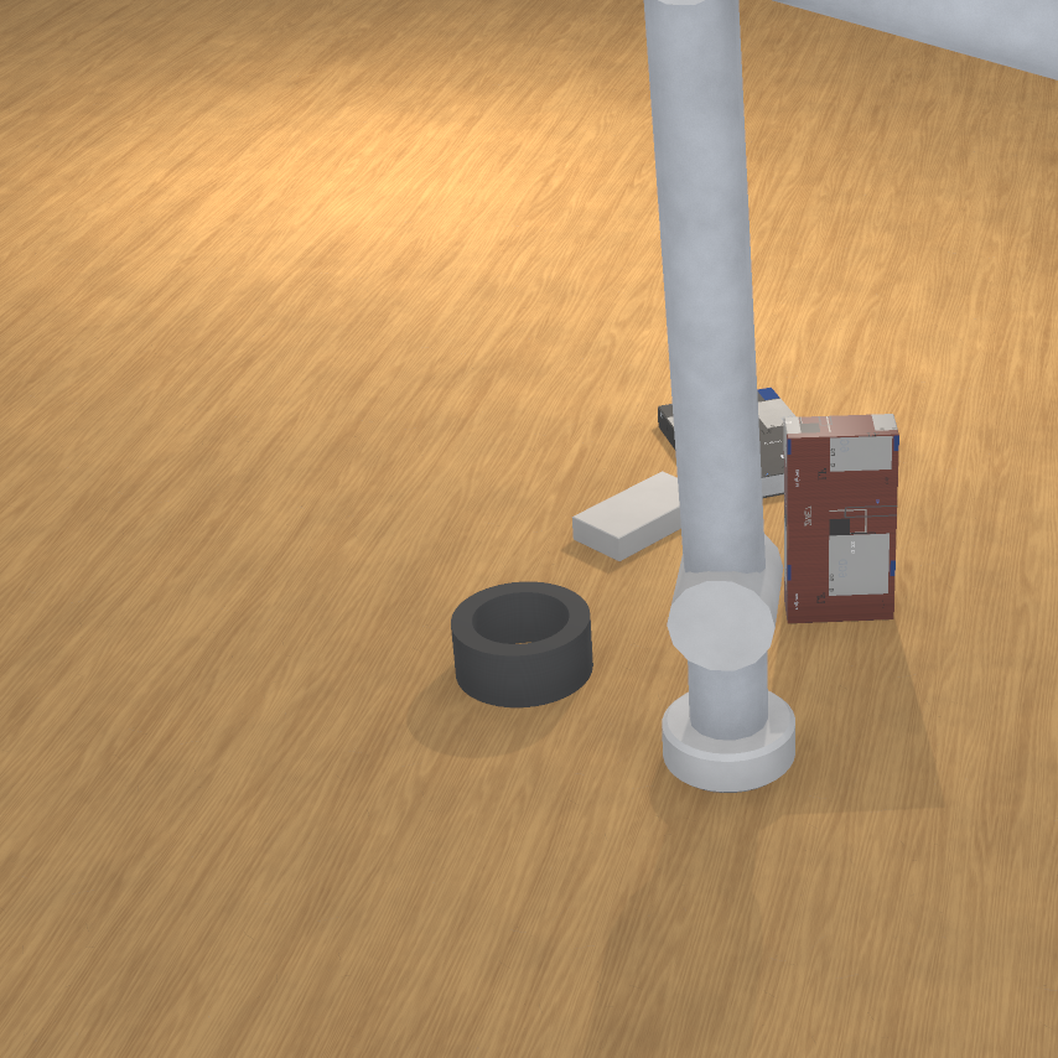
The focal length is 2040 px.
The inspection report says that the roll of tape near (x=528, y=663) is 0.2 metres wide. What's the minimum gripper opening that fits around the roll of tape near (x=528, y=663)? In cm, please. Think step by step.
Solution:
Physical size ≈ 20.0 cm (from the question)
No estimate is needed, so the answer is 20.0 cm.
